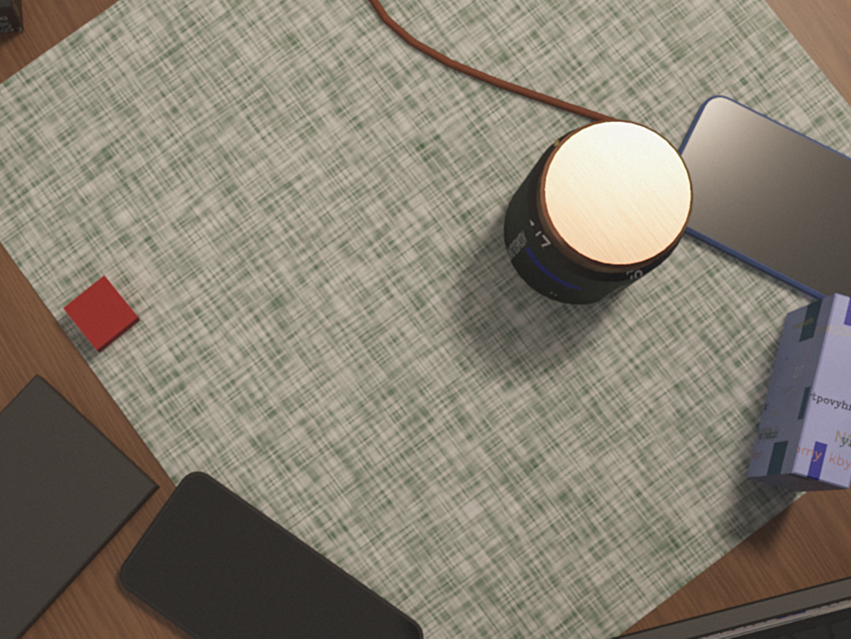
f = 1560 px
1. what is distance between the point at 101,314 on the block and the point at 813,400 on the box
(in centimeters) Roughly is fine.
34 cm
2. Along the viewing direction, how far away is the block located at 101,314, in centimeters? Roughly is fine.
78 cm
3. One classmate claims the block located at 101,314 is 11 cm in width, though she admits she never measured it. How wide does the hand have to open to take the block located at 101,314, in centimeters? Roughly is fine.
3 cm
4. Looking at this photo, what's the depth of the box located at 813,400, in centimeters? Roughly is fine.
72 cm
